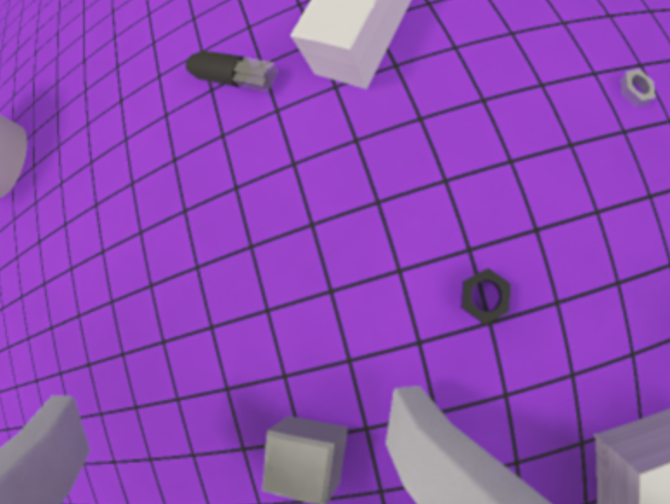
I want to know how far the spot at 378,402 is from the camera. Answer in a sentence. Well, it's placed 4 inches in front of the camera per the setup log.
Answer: The depth is 4 inches.
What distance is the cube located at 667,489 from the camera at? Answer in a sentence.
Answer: The camera is 2 inches from the cube located at 667,489.
